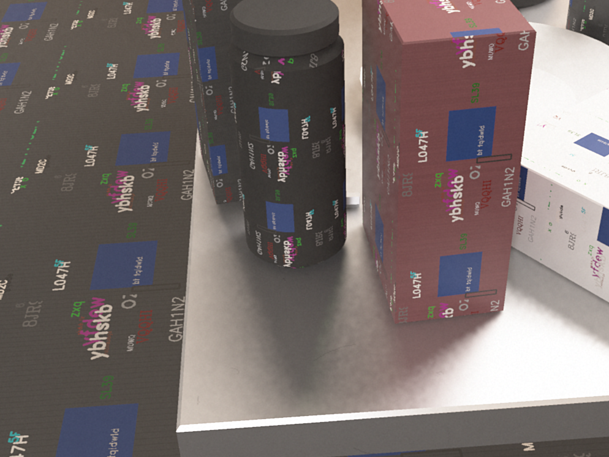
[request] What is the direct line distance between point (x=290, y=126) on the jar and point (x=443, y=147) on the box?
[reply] 84 millimetres.
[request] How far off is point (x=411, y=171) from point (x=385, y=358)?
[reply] 100 millimetres.
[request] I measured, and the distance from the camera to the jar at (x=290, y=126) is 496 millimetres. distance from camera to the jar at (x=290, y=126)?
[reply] 496 millimetres.
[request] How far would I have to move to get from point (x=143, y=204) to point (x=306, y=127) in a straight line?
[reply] 1337 millimetres.
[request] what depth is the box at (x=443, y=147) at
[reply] 451 millimetres.
